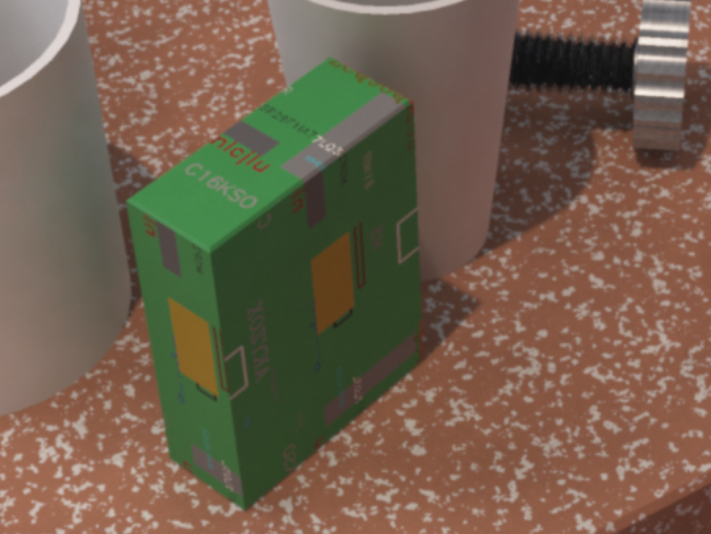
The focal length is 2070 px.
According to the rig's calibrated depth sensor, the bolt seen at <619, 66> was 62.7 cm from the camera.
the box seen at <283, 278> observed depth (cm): 50.8
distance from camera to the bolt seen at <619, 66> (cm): 62.7
